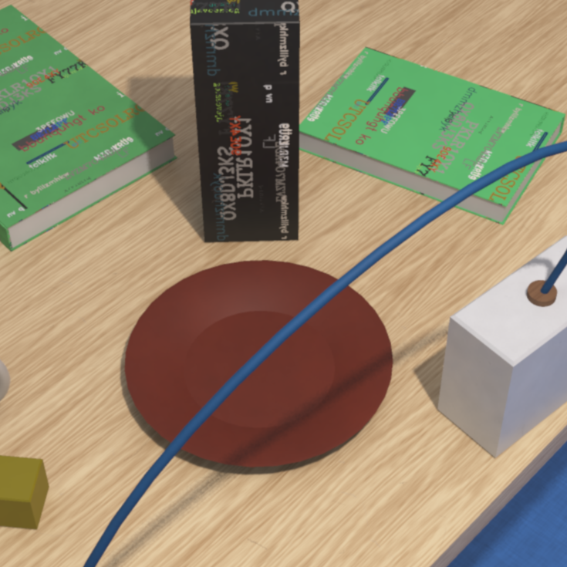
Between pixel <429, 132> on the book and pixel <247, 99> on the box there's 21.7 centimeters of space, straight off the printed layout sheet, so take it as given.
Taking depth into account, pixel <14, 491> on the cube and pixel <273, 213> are 30.2 centimeters apart.
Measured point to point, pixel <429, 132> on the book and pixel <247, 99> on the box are 21.7 centimeters apart.
